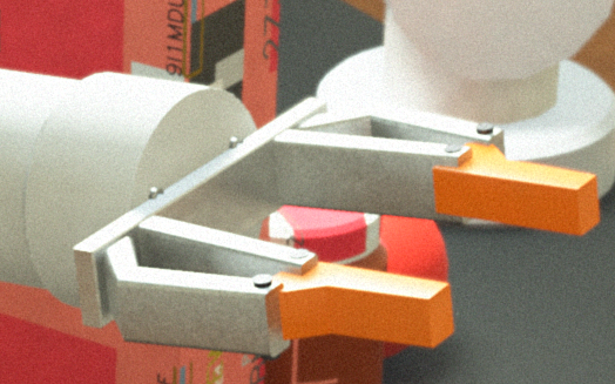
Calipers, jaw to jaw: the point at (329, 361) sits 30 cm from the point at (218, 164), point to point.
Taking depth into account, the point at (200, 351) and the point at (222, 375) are 1.9 cm apart.
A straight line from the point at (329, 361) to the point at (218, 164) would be 30 cm long.
